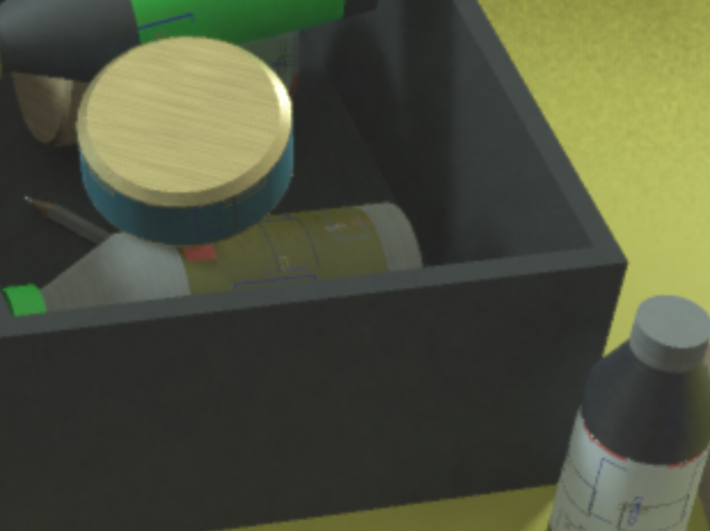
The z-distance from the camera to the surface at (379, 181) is 212cm.
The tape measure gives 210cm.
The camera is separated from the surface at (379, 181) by 210cm.
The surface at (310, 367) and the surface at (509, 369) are 9cm apart.
